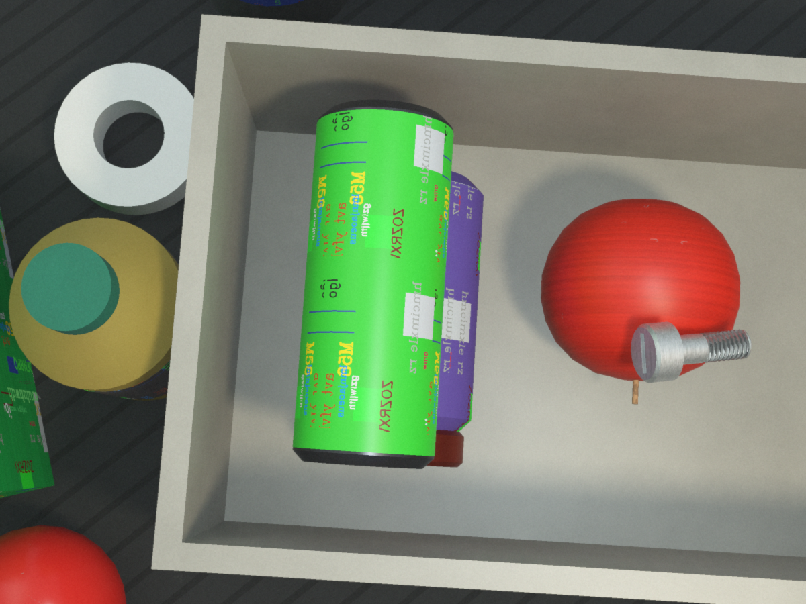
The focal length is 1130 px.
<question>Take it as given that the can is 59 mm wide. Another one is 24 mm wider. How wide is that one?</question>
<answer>It works out to 83 mm.</answer>
